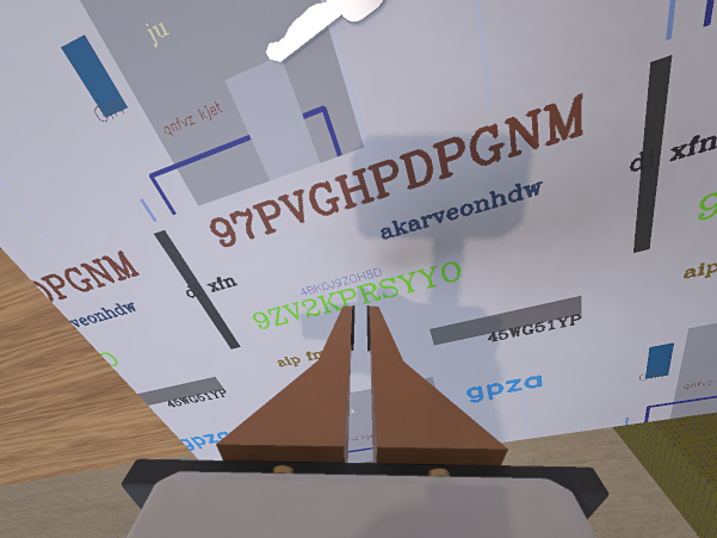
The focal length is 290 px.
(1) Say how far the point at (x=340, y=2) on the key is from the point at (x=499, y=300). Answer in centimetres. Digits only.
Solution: 15.5
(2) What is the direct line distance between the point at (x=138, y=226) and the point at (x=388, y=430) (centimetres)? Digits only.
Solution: 15.9
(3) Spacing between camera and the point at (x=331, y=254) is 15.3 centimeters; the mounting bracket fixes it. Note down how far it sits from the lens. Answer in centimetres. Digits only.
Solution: 15.3
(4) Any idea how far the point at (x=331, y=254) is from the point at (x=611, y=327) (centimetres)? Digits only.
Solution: 16.6
